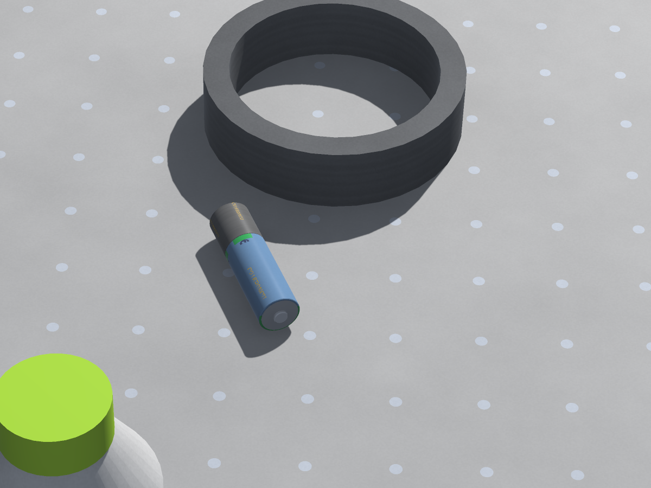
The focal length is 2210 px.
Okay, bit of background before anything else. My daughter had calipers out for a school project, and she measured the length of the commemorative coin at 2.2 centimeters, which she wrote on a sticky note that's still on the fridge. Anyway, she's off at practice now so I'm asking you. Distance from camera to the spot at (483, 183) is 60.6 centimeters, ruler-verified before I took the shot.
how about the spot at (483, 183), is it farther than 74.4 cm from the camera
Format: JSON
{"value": false}
